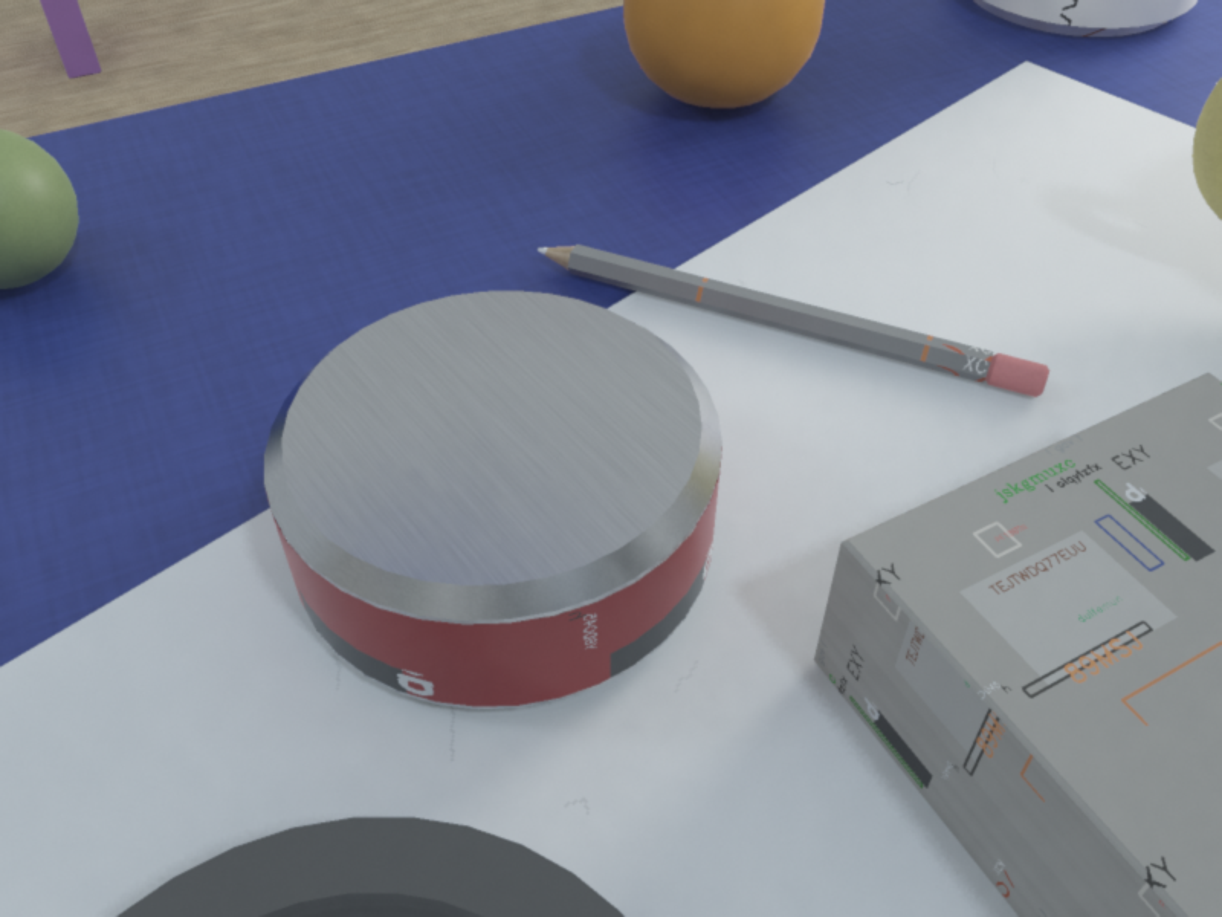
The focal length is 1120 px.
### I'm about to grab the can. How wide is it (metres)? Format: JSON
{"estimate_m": 0.079}

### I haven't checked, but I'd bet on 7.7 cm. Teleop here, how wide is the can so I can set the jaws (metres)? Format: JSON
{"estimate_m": 0.079}

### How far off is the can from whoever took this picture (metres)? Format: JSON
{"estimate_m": 0.194}

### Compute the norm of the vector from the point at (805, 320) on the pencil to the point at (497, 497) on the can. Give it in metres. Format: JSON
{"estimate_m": 0.111}

